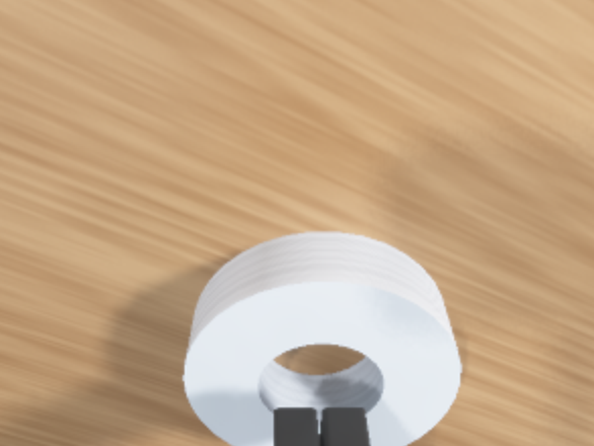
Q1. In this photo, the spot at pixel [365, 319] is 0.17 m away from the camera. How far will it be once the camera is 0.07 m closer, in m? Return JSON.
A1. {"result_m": 0.1}

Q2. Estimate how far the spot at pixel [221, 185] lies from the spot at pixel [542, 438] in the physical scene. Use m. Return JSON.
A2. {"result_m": 0.178}

